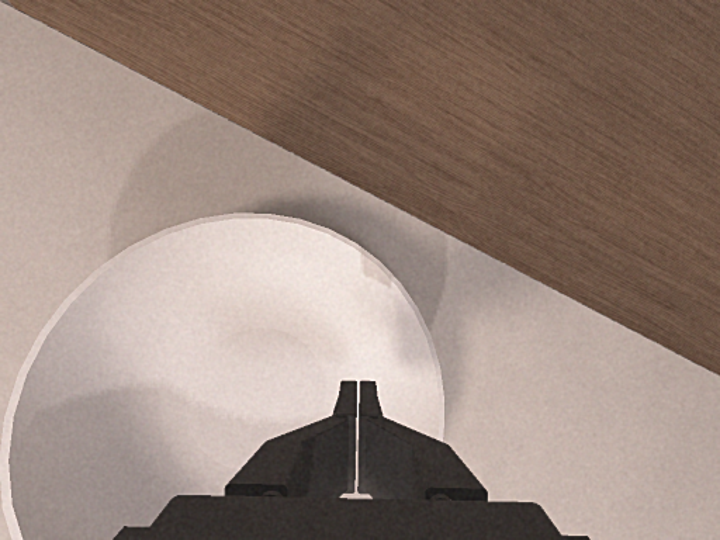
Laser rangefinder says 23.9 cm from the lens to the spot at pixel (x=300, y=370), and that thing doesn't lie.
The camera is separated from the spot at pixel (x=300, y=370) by 23.9 cm.
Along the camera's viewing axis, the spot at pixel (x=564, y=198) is 136.9 cm out.
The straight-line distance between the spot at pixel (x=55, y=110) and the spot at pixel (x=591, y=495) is 49.8 cm.
